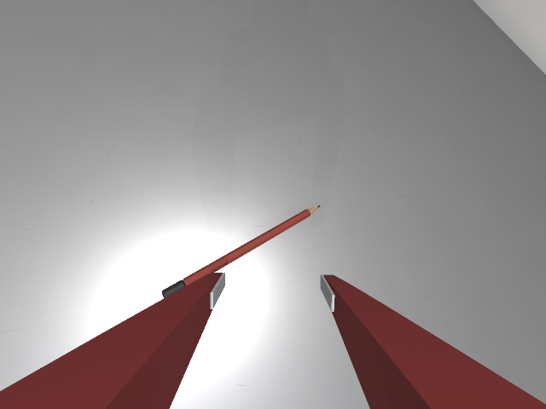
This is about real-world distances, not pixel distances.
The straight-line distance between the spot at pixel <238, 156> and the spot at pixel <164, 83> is 11 centimetres.
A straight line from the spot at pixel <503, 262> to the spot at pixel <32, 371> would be 42.3 centimetres long.
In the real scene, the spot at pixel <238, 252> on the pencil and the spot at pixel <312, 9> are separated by 44 centimetres, point to point.
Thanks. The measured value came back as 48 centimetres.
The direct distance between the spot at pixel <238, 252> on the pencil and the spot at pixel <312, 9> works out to 48 centimetres.
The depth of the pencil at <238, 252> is 18.3 centimetres.
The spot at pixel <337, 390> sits 16.9 centimetres from the camera.
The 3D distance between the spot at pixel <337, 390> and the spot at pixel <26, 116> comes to 34.2 centimetres.
